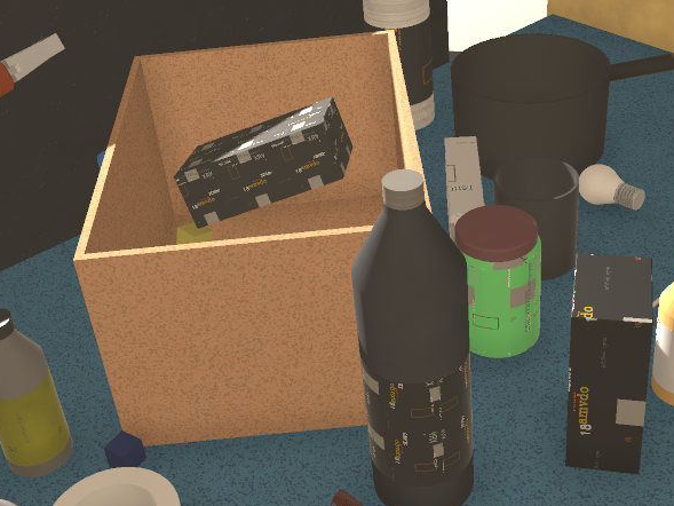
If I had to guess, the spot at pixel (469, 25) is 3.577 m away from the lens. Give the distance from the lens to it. approximately 3.5 m
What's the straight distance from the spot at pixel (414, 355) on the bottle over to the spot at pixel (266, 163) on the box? approximately 0.321 m
